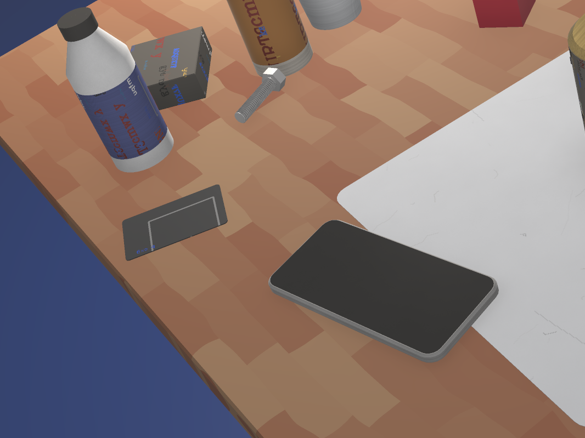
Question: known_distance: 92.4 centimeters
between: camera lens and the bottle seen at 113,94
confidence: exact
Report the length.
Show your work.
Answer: Distance ≈ 92.4 cm (given)
Edges: (71, 10), (150, 167)
Apparent size = √((150 − 71)² + (167 − 10)²) = 176 px
Focal length ≈ 1100 px
True size = distance × apparent size ÷ focal length = 92.4 × 176 ÷ 1100 = 14.8 cm
